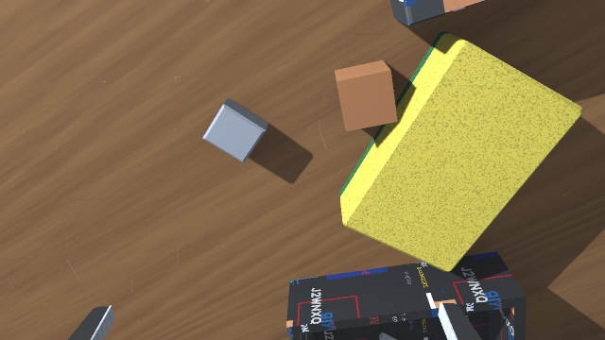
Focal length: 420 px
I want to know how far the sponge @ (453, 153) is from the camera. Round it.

21 centimeters

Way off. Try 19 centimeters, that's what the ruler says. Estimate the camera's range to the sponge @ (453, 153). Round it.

19 centimeters

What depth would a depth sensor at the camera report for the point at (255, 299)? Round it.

27 centimeters

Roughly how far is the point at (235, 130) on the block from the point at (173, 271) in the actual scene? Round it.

11 centimeters

